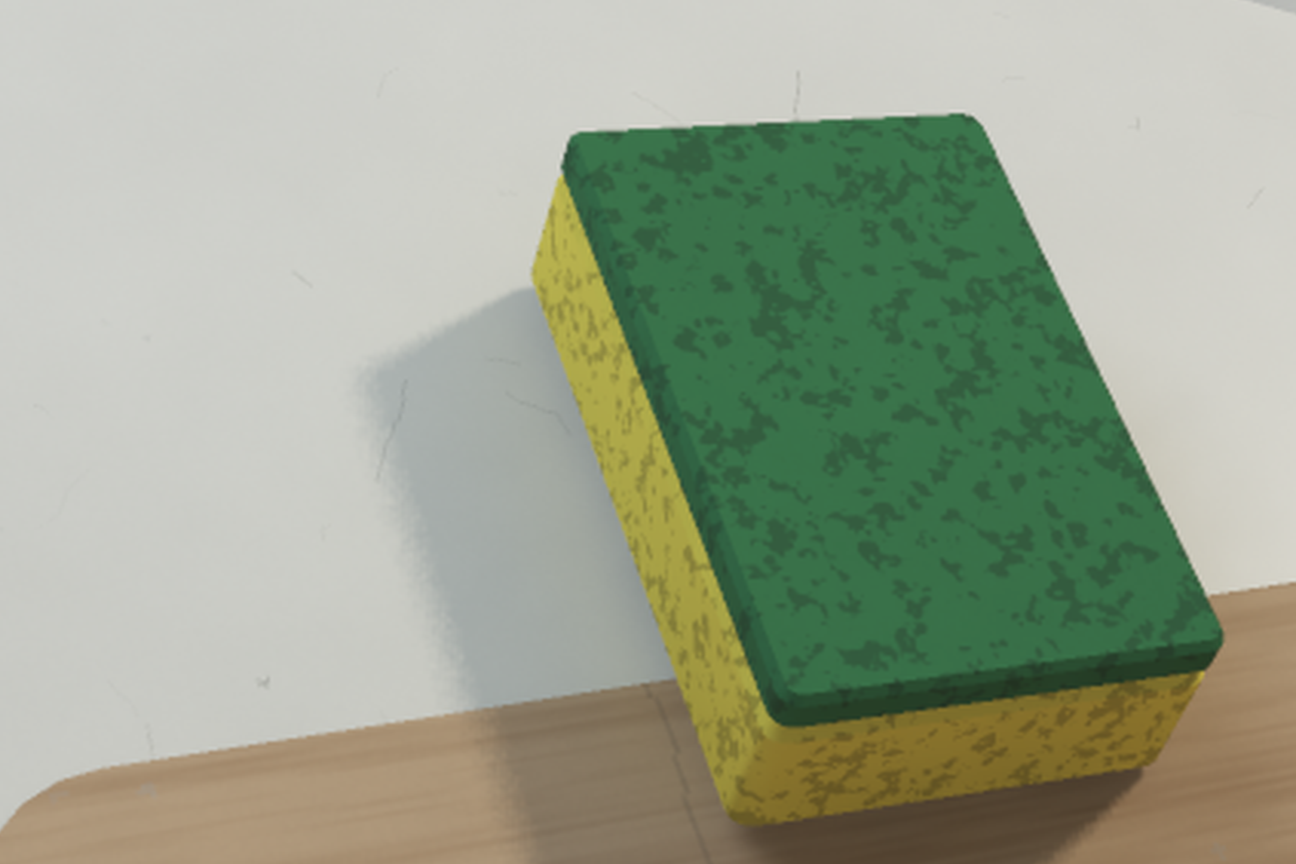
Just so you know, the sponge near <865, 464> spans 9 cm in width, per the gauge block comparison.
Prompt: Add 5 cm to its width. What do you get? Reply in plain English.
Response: That would be 14 cm.

